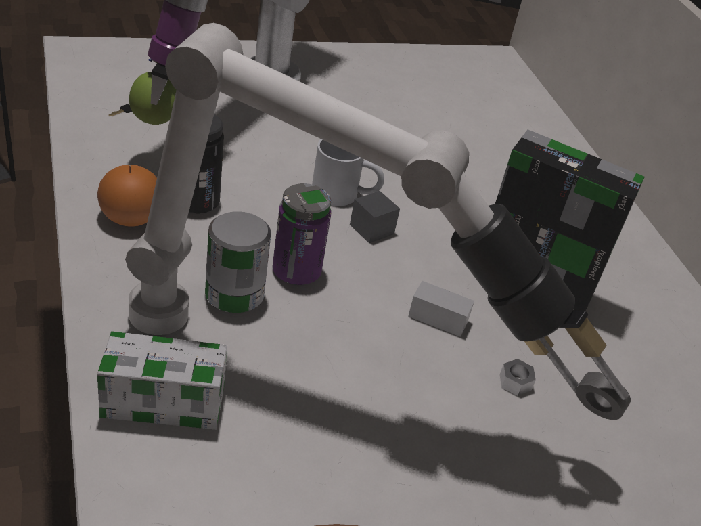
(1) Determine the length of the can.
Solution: Around 0.13 m.
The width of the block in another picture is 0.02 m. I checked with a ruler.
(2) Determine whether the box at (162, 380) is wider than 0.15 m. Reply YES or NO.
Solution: NO.
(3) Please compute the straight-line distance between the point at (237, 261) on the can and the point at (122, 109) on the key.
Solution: Around 0.49 m.
